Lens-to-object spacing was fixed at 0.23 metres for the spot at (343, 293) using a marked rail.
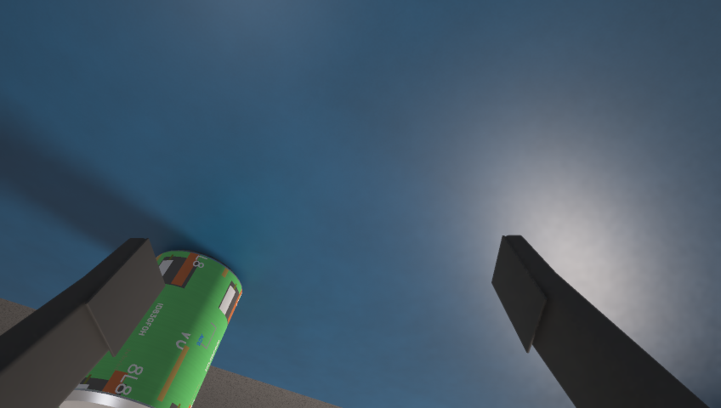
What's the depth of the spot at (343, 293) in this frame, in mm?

230 mm.

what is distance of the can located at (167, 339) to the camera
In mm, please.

That's 177 mm.

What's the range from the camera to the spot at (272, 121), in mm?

150 mm from the camera.

